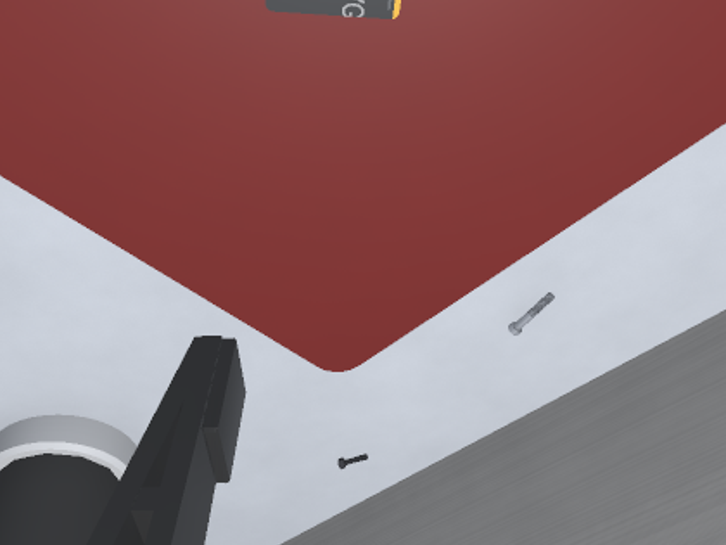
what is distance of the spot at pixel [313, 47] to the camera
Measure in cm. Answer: 31.1 cm
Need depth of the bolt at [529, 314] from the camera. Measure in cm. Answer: 43.2 cm
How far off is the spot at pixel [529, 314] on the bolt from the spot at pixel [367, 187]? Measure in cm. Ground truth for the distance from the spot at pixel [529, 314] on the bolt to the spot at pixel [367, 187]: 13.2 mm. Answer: About 13.2 cm, going by the photo. Is 13.2 mm a typo?
